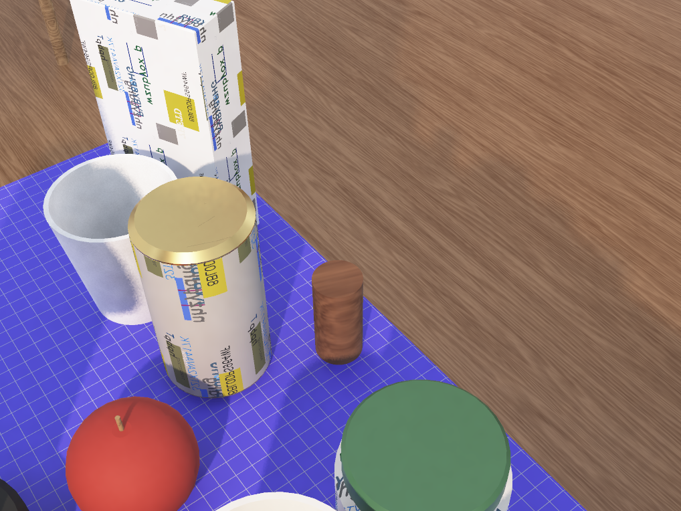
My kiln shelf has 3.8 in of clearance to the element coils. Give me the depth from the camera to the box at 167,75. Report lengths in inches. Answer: I'd say 19 in.
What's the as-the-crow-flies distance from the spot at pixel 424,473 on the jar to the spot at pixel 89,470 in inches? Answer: The distance is about 6.5 in.
